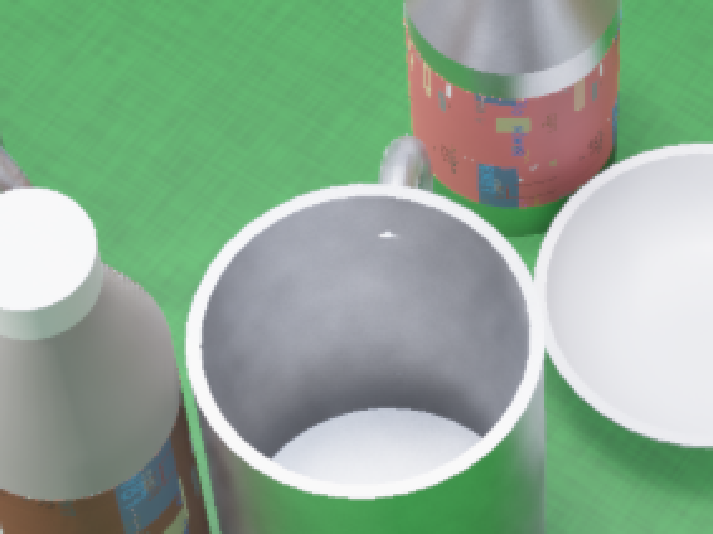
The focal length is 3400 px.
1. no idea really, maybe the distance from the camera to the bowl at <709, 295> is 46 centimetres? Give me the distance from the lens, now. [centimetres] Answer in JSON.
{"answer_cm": 89.8}
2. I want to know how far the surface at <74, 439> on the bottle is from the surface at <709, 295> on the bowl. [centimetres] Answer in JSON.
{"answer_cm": 21.4}
